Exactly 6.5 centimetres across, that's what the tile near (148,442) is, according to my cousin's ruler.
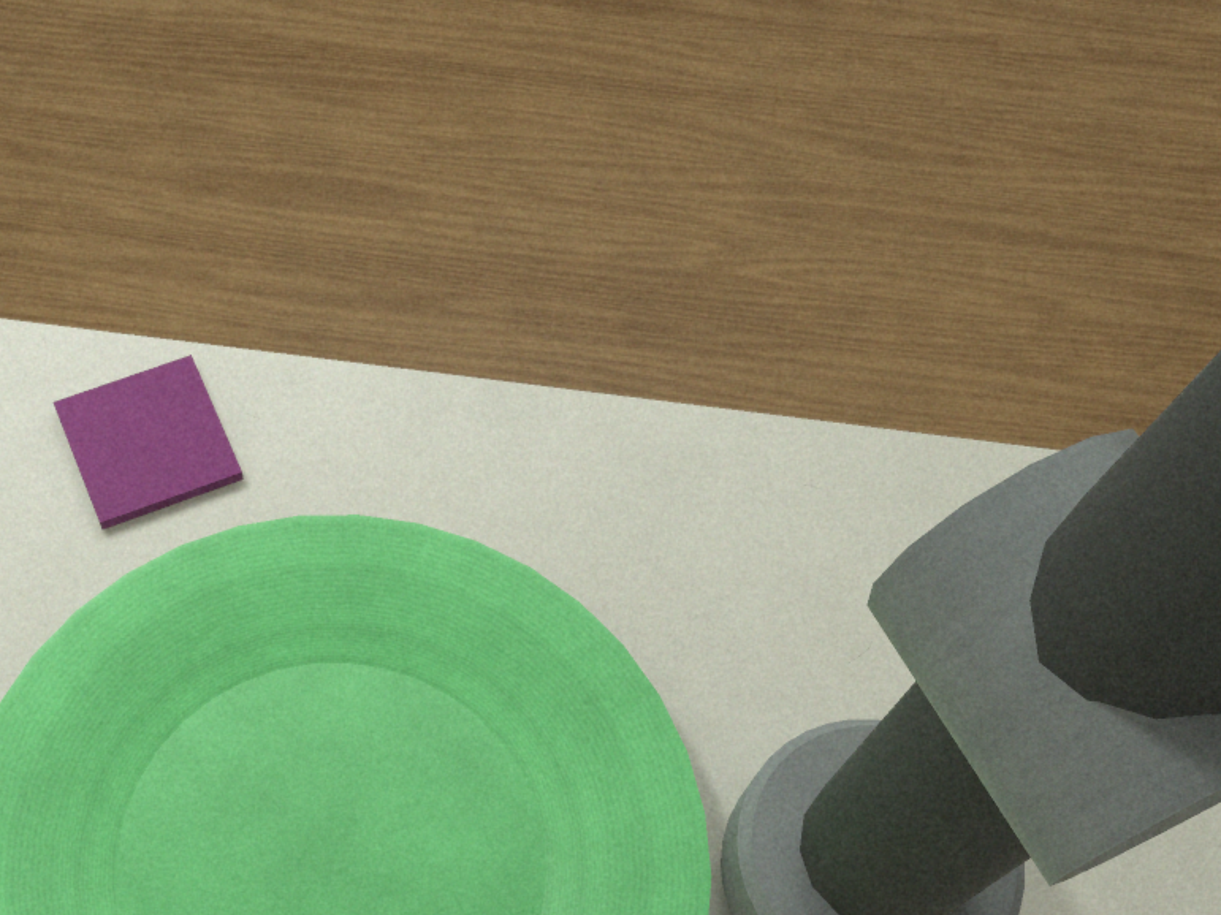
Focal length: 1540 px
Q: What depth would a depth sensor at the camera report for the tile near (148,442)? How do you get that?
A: Physical span ≈ 6.5 cm (your figure)
Edge pixels: (77, 466), (217, 416)
Span in the image = √((217 - 77)² + (466 - 416)²) = 149 px
Distance = focal length · physical span / span in the image = 1540 · 6.5 / 149 = 67.2 cm
